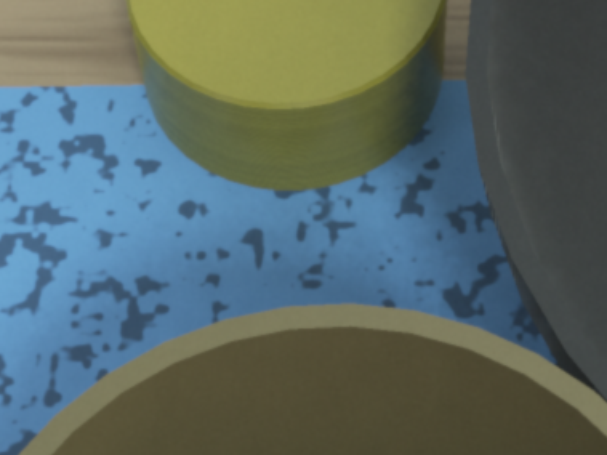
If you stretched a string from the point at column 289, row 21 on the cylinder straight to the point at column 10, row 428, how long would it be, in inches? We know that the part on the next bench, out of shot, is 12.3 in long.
~3.3 in
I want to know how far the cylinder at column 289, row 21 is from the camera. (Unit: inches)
~10.8 in
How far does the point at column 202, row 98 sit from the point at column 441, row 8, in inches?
~1.8 in
